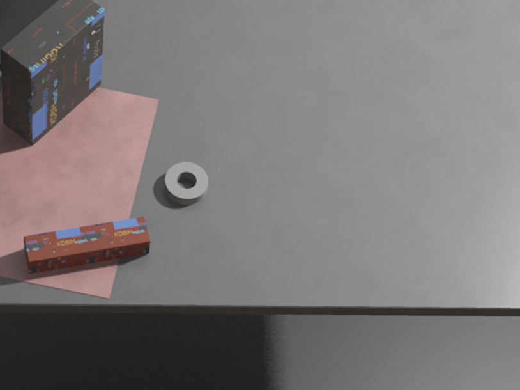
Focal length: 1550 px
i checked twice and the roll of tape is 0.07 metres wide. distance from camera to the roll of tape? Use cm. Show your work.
Real size ≈ 7.0 cm (as stated)
Endpoints: (165, 180), (207, 187)
Size in the image = √((207 - 165)² + (187 - 180)²) = 43 px
Depth = focal length · real size / size in the image = 1550 · 7.0 / 43 = 252.3 cm
